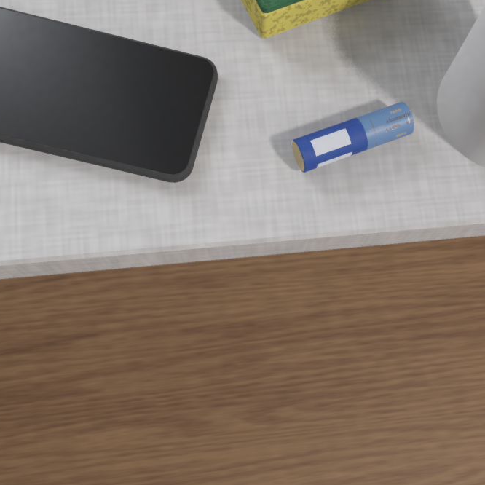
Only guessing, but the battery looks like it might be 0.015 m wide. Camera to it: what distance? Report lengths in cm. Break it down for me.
True size: about 1.8 cm
Endpoints: (347, 120), (359, 152)
Apparent size = sqrt((359 - 347)^2 + (152 - 120)^2) = 34 px
Focal length: about 650 px
Distance = focal length * true size / apparent size = 650 * 1.8 / 34 = 34.4 cm
